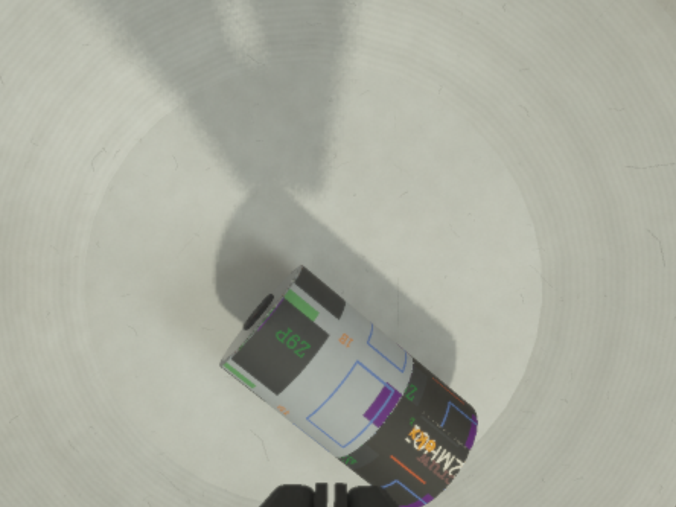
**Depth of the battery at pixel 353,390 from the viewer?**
The battery at pixel 353,390 has a depth from the camera of 14.5 cm.

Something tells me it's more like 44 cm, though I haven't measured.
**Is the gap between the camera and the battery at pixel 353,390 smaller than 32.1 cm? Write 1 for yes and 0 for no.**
1

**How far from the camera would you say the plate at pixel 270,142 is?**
In camera coordinates, the plate at pixel 270,142 has a depth of 16.5 cm.

